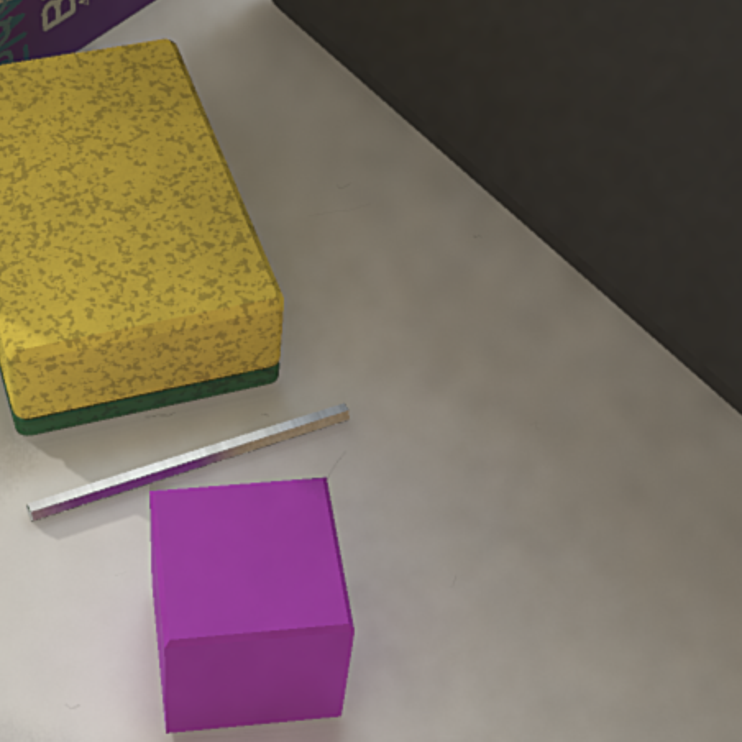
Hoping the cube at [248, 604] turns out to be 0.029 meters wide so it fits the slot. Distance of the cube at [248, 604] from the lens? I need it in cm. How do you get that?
Actual size ≈ 3.8 cm
Endpoints: (154, 612), (347, 594)
Size in pixels = sqrt((347 - 154)^2 + (612 - 594)^2) = 194 px
Focal length ≈ 1650 px
Distance from the camera = focal length * actual size / size in pixels = 1650 * 3.8 / 194 = 32.3 cm
